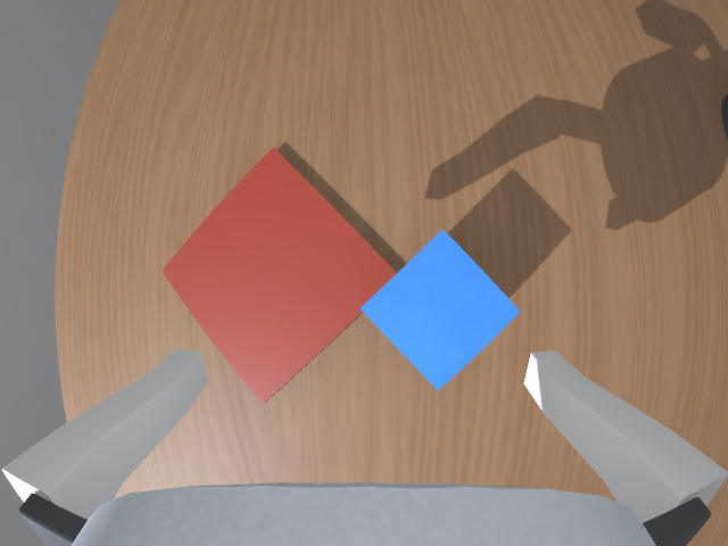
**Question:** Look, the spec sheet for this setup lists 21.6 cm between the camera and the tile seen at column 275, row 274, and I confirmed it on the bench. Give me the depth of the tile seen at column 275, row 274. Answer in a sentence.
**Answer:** The camera sees the tile seen at column 275, row 274 at a depth of 21.6 cm.

